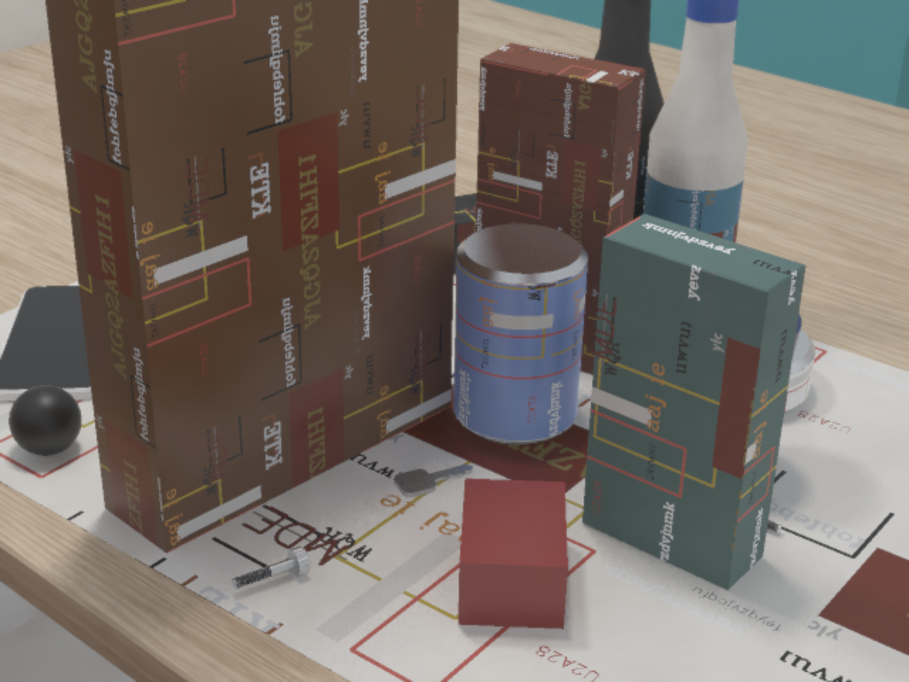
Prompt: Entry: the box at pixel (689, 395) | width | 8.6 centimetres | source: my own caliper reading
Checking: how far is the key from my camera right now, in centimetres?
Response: 73.6 centimeters

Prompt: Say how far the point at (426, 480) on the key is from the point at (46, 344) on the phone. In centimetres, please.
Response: 25.2 centimeters

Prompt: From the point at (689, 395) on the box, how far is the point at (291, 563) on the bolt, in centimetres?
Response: 19.3 centimeters

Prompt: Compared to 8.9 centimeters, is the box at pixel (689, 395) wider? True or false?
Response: false

